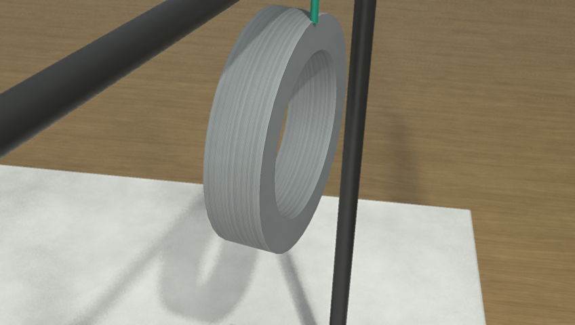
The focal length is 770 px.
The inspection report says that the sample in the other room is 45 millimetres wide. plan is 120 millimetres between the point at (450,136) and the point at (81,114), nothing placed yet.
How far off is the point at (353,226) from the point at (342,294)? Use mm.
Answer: About 49 millimetres.
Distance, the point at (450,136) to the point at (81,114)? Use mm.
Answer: Roughly 1273 millimetres.
